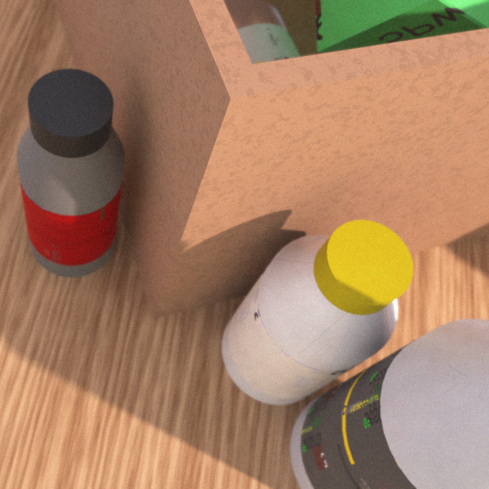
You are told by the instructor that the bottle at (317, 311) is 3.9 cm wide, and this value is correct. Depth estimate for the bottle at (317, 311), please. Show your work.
Actual span ≈ 3.9 cm (given)
Edge pixels: (280, 250), (353, 367)
Apparent span = √((353 - 280)² + (367 - 250)²) = 138 px
Focal length ≈ 610 px
Distance from the camera = focal length × actual span / apparent span = 610 × 3.9 / 138 = 17.2 cm
